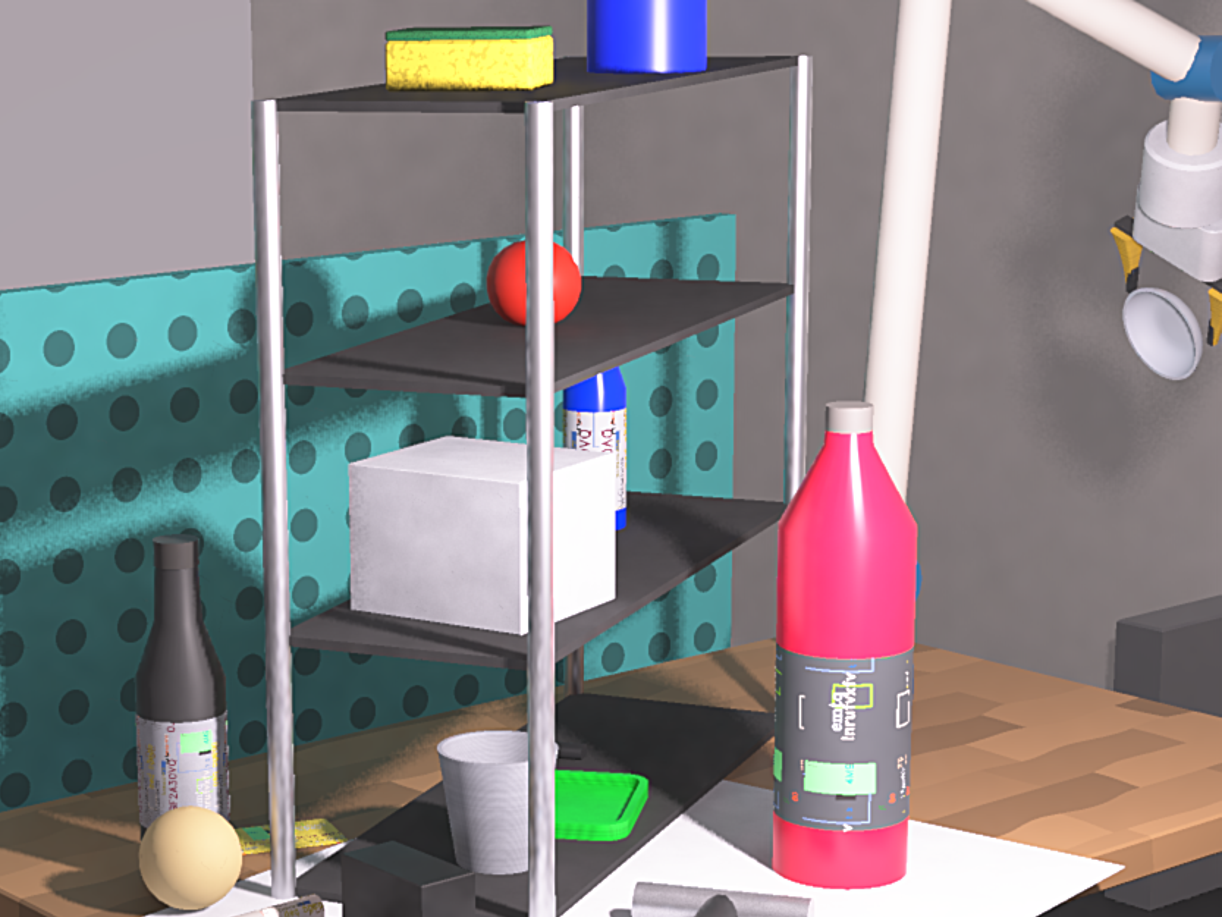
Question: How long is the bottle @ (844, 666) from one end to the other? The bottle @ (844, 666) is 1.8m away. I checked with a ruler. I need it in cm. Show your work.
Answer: Depth ~ 180.0 cm (from the question)
Edges: (840, 889), (849, 401)
Span in pixels = sqrt((849 - 840)**2 + (889 - 401)**2) = 488 px
Focal length ~ 2860 px
True span = depth * span in pixels / focal length = 180.0 * 488 / 2860 = 30.7 cm
